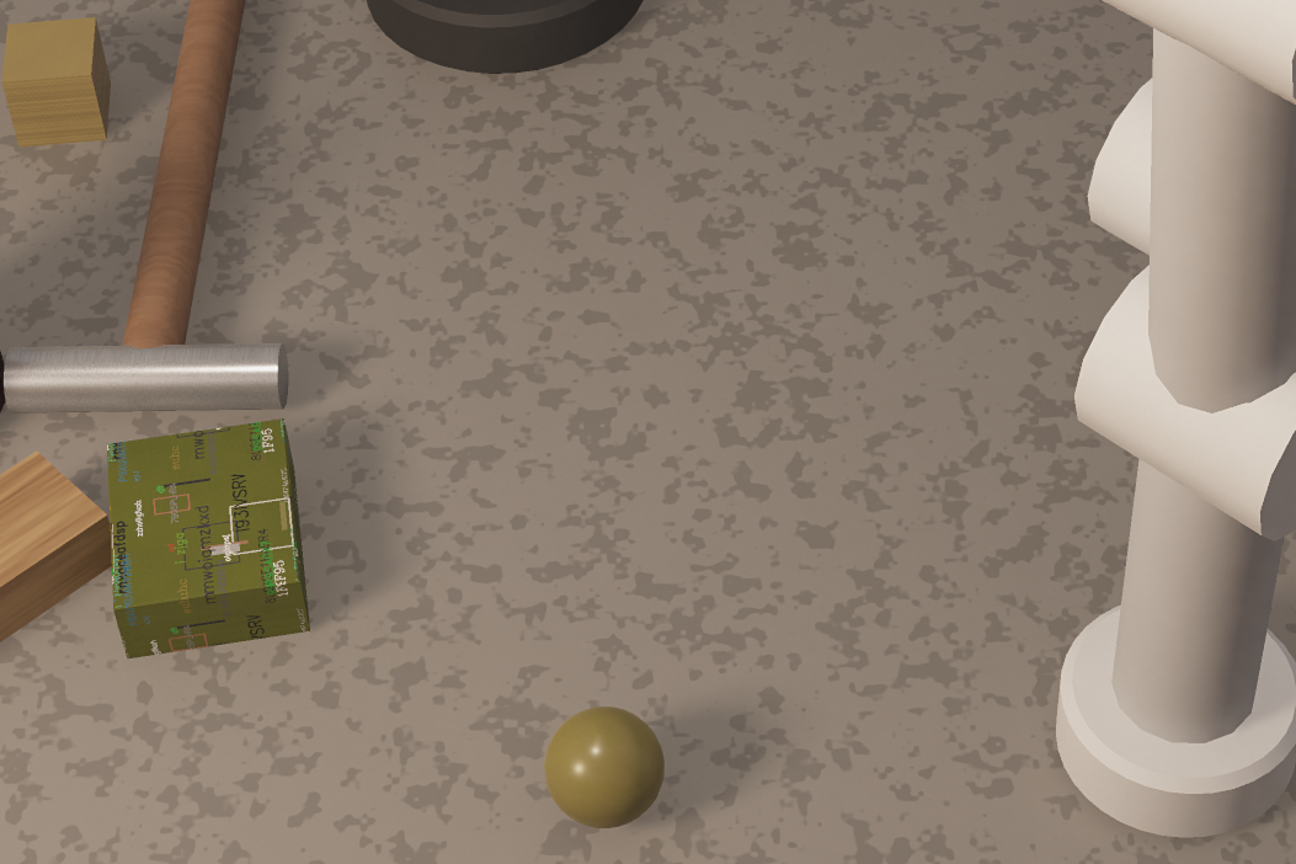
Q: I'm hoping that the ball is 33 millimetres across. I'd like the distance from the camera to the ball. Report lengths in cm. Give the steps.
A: Real span ≈ 4.2 cm
Edge pixels: (544, 767), (664, 767)
Span in pixels = 664 - 544 = 120 px
Focal length ≈ 2910 px
Distance = focal length · real span / span in pixels = 2910 · 4.2 / 120 = 101.8 cm
